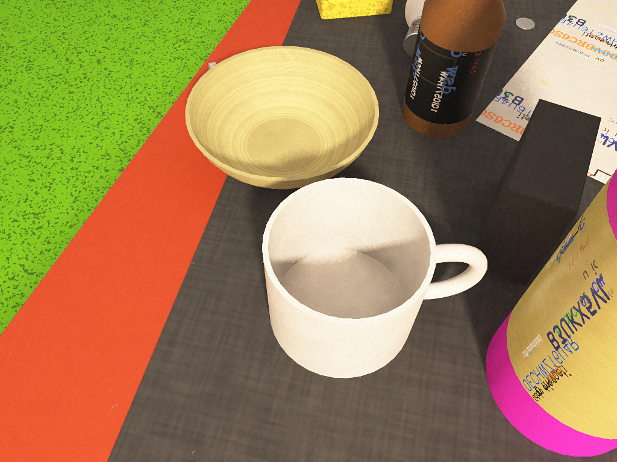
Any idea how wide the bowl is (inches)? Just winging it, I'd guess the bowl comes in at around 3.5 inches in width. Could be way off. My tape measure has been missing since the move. about 5.4 inches
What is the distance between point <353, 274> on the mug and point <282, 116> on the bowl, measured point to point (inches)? about 6.1 inches
